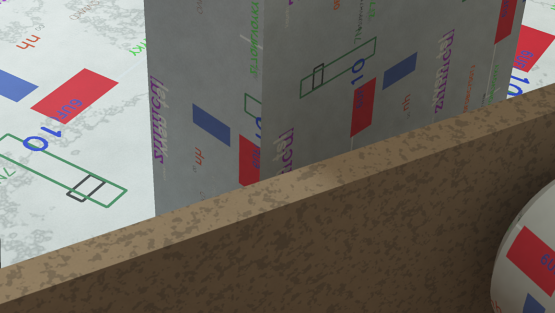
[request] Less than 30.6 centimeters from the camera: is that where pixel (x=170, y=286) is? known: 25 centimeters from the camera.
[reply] yes
